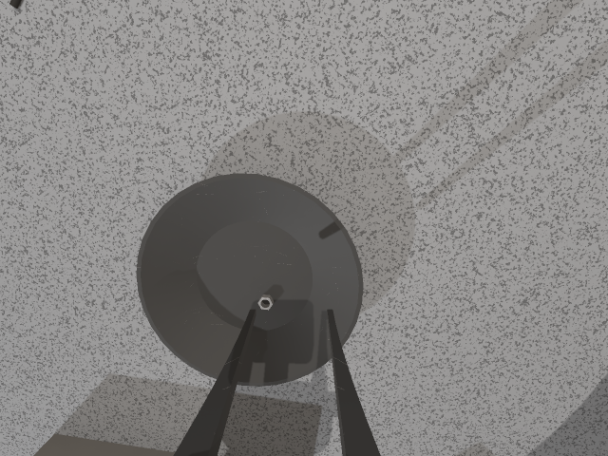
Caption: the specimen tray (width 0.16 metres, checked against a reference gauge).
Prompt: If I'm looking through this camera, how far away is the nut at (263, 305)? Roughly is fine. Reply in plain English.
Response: The depth is 0.22 metres.

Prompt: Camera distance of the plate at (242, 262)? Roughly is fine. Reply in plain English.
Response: Somewhere near 0.22 metres.

